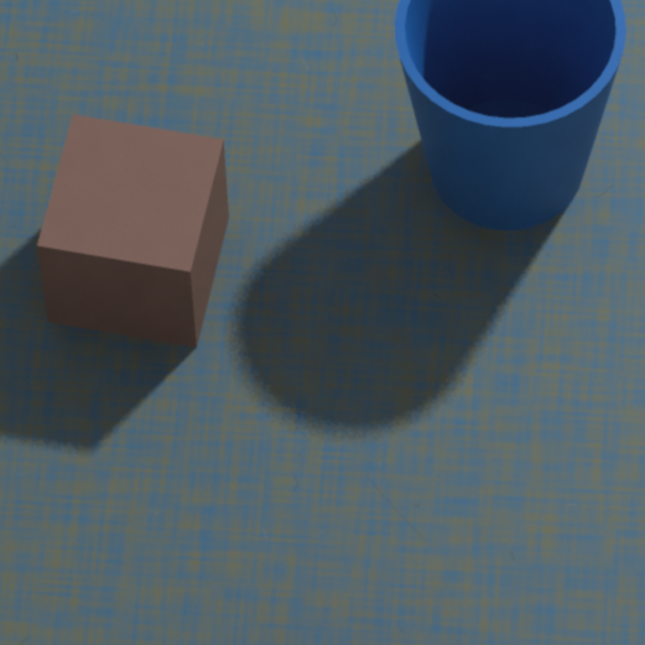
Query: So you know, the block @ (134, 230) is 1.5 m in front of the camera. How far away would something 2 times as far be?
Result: 3 m.
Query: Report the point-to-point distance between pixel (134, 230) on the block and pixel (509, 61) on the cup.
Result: About 0.14 m.
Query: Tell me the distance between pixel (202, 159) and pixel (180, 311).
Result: About 0.05 m.
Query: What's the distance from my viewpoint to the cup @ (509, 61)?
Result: About 1.56 m.
